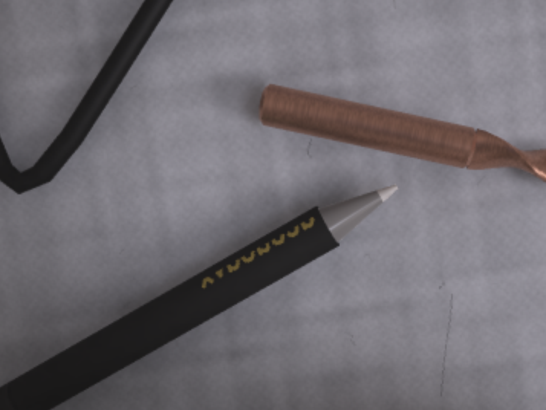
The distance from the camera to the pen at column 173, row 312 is 4.9 inches.
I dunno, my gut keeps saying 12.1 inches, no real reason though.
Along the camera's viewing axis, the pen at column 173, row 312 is 4.9 inches out.
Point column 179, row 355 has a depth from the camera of 5.3 inches.
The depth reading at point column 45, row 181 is 5.3 inches.
